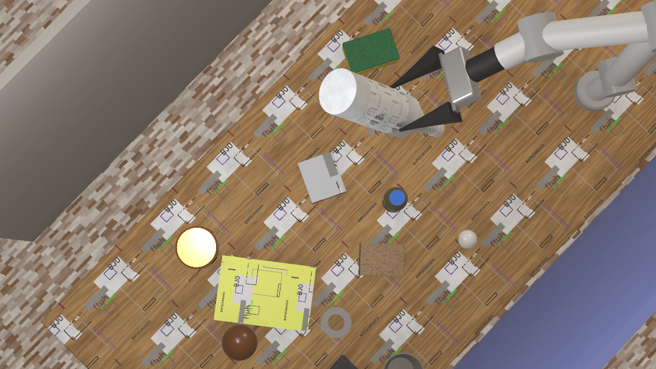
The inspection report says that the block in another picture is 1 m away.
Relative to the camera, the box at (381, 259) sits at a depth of 2.04 m.
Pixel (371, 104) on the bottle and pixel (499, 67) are 0.21 m apart.
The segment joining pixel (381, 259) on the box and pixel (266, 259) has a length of 0.24 m.
